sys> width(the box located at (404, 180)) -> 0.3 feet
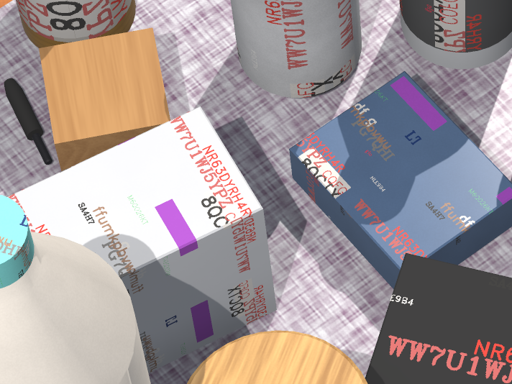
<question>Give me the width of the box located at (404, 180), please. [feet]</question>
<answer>From what you told me, 0.3 feet.</answer>
